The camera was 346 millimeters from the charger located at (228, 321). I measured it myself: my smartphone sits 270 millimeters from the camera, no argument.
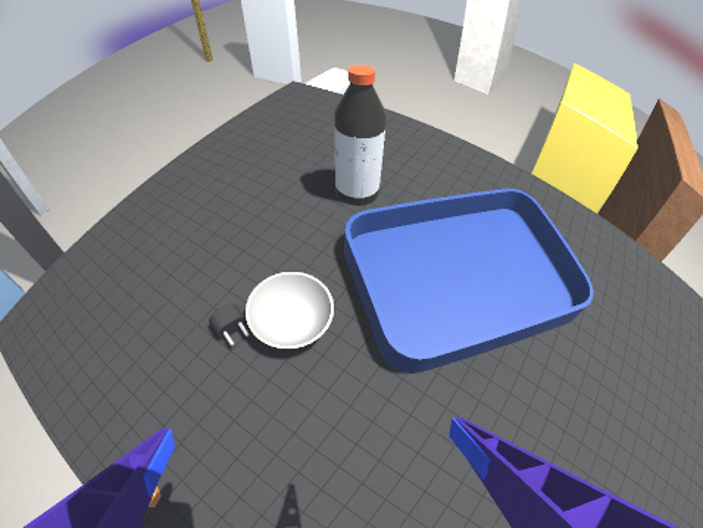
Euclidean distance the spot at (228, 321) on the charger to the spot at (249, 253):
107 millimeters
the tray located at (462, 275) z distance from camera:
421 millimeters
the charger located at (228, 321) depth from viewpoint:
346 millimeters
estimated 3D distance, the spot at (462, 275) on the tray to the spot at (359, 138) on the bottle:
192 millimeters
